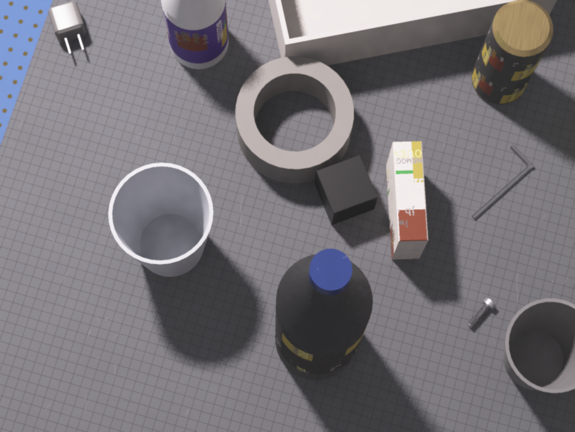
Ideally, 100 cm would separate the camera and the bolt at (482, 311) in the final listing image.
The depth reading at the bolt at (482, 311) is 123 cm.
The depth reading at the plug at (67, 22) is 128 cm.
